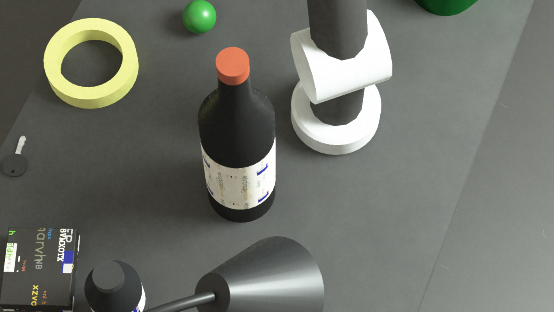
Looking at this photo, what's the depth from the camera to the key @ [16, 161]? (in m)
1.358

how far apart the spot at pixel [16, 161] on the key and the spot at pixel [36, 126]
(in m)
0.05

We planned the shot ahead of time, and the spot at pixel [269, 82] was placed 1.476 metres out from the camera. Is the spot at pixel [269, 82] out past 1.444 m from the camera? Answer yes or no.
yes

